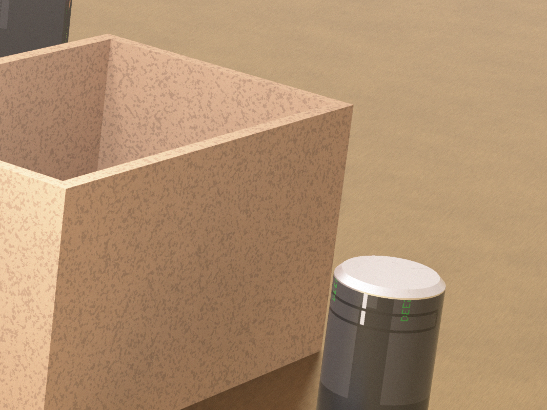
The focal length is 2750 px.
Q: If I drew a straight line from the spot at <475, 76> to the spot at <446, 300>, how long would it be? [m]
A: ~0.66 meters
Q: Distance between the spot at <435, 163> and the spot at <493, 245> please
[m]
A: Close to 0.21 meters.
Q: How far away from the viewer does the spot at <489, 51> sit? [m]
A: Somewhere near 2.67 meters.
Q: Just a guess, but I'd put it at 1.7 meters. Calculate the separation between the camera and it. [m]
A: It's about 2.67 meters away.
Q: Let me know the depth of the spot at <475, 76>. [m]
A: Roughly 2.58 meters from the viewpoint.
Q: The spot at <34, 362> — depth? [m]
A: It's about 1.57 meters away.
